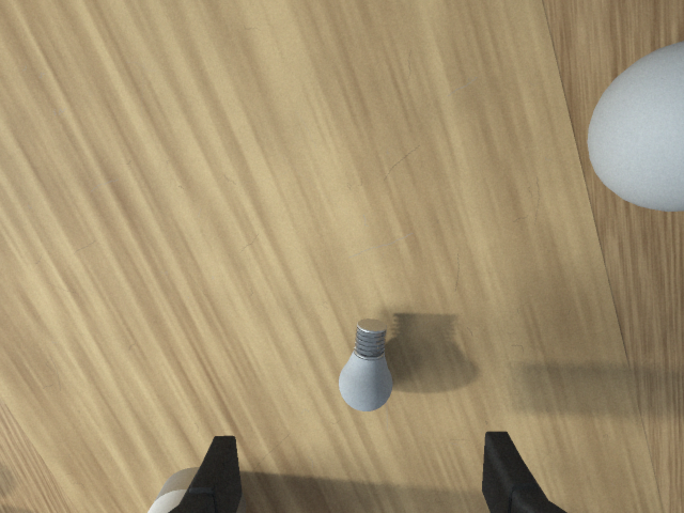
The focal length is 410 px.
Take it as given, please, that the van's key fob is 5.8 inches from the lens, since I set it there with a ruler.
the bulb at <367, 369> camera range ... 7.1 inches.
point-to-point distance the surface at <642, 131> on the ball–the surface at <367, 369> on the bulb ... 5.2 inches.
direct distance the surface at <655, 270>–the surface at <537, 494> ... 4.9 inches.
